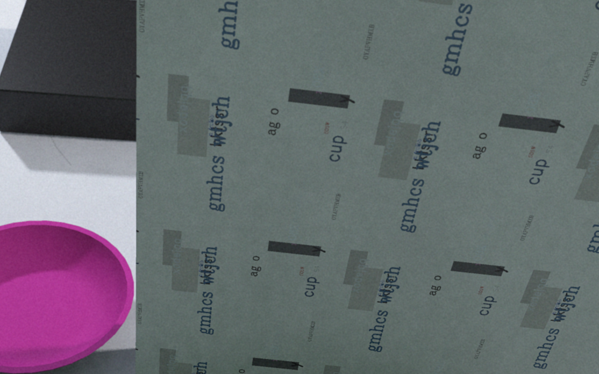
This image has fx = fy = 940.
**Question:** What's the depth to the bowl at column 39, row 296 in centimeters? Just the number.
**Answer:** 41.8

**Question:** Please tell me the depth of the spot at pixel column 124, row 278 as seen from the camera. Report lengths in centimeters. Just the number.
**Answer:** 41.6

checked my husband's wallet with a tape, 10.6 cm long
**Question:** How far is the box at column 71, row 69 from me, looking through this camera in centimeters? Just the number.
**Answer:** 50.7

